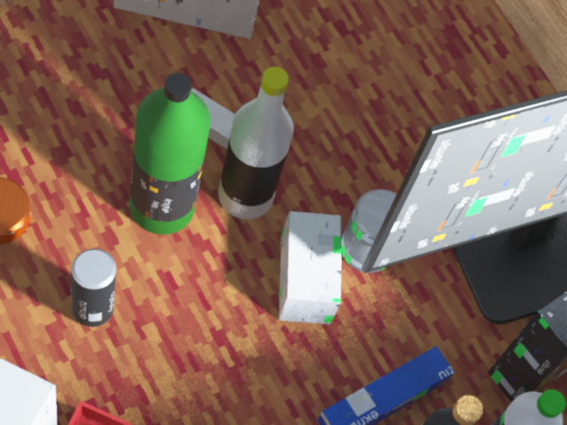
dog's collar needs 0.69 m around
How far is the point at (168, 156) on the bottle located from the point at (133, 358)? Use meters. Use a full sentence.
Going straight from the point at (168, 156) on the bottle to the point at (133, 358) covers 0.28 m.

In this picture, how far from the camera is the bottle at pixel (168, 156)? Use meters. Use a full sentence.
The scene depth at the bottle at pixel (168, 156) is 1.58 m.

